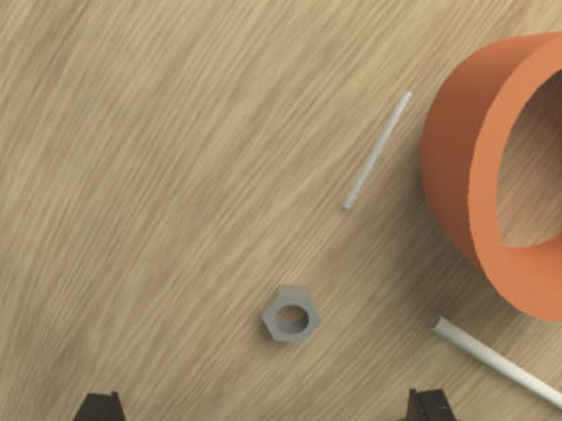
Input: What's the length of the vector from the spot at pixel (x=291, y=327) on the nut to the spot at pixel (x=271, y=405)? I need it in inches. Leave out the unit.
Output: 1.8
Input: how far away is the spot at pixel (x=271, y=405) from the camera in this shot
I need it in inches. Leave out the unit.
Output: 7.5
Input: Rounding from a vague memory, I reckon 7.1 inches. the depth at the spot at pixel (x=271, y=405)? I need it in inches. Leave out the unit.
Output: 7.5
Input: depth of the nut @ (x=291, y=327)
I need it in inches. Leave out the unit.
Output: 6.8
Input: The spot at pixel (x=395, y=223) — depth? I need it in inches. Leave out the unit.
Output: 6.5
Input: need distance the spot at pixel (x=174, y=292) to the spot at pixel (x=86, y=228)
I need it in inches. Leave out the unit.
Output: 1.7
